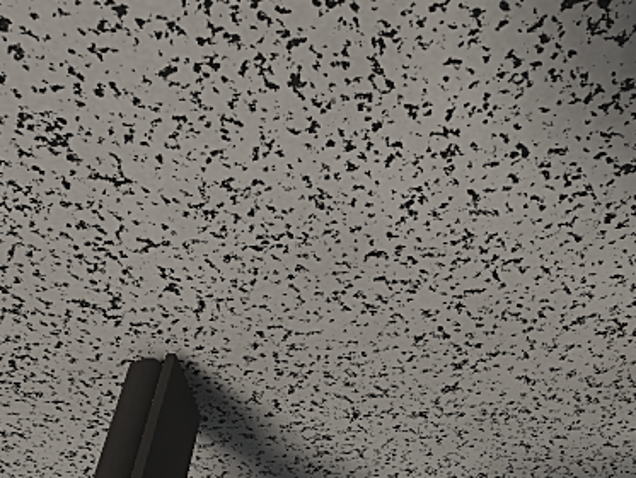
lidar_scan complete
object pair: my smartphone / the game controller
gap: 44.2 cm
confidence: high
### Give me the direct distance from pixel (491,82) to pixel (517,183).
1.6 cm

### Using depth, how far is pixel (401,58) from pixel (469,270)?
3.6 cm

